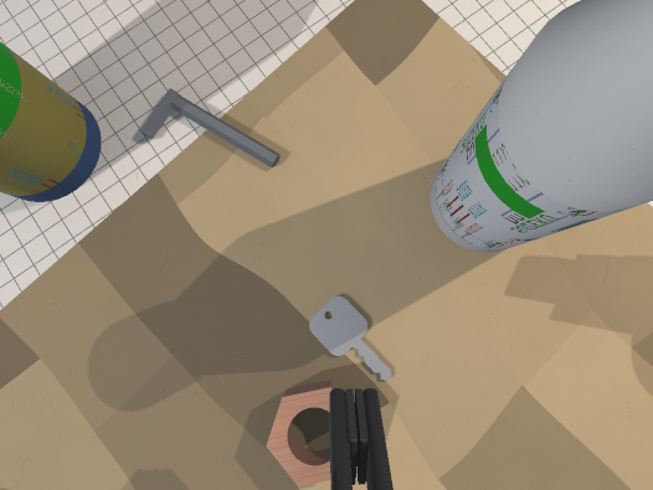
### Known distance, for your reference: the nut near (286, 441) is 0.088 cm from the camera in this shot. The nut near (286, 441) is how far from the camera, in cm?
I think there's been a mix-up: it looks like 20.4 cm, not 0.088 cm.

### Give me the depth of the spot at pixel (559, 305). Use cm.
22.7 cm.

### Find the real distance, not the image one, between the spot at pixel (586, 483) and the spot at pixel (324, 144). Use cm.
21 cm.

